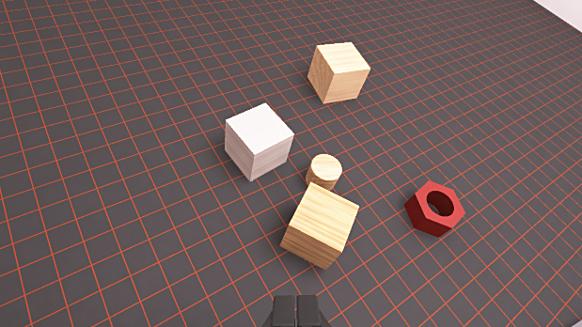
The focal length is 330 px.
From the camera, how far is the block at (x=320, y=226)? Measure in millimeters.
The depth is 220 mm.
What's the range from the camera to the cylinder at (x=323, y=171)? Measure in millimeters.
Around 268 mm.
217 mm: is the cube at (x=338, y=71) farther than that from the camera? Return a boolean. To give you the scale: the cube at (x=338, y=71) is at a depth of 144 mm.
false
